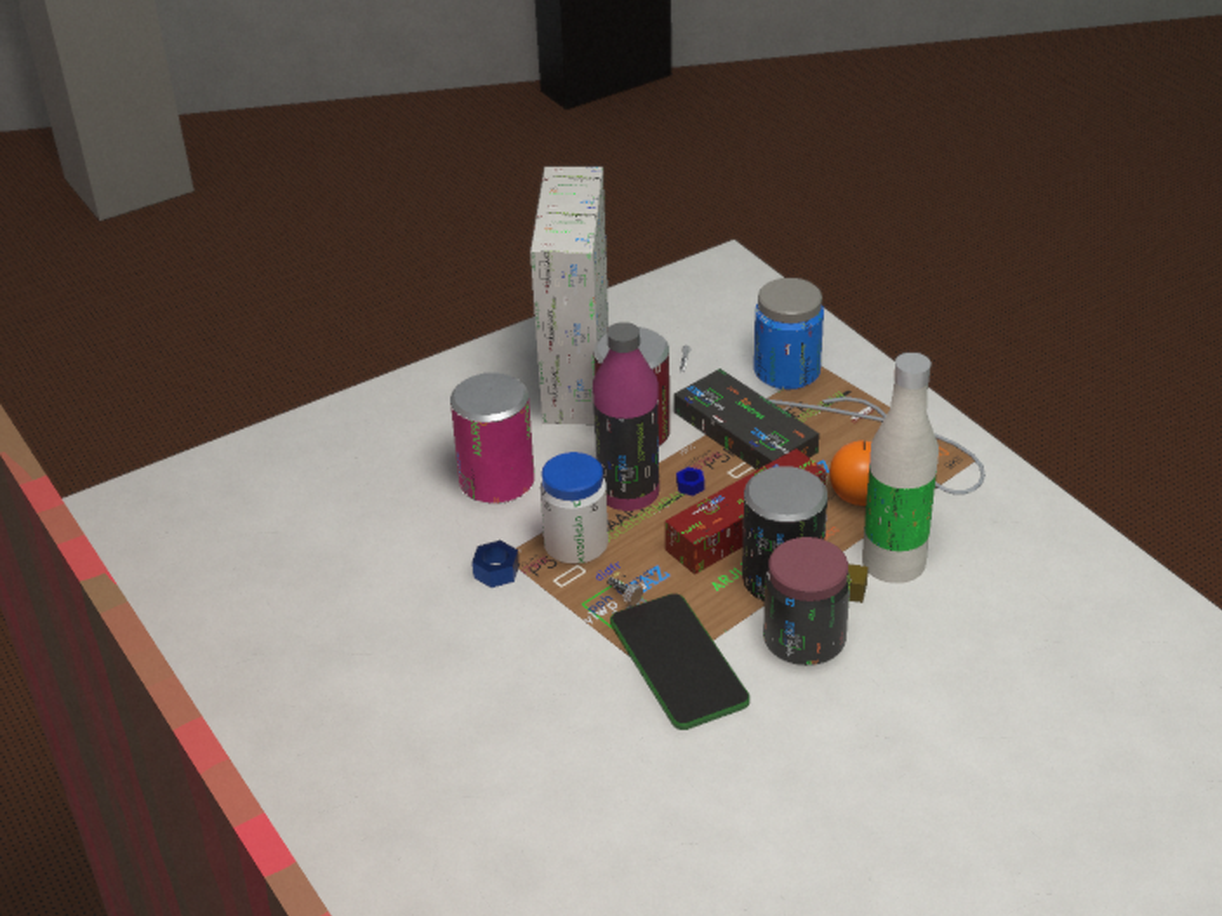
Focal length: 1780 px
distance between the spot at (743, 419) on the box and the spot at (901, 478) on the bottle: 0.27 m
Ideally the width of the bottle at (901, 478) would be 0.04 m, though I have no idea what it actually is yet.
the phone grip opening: 0.07 m
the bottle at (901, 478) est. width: 0.06 m
